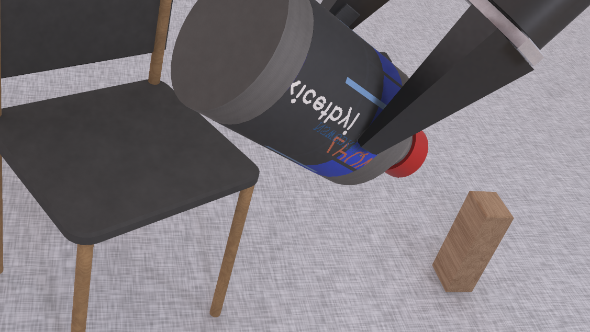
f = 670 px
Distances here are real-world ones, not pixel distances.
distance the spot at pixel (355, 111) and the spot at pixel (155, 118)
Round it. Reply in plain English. It's about 126 cm.
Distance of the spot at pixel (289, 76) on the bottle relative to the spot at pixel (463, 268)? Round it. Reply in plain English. They're about 175 cm apart.
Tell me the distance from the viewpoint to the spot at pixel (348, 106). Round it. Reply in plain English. That's 28 cm.
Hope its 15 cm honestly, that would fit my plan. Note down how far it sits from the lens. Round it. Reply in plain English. I'd estimate 28 cm.
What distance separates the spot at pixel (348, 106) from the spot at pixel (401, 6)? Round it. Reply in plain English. My estimate is 363 cm.
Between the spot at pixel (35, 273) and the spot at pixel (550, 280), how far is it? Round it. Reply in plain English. That's roughly 152 cm.
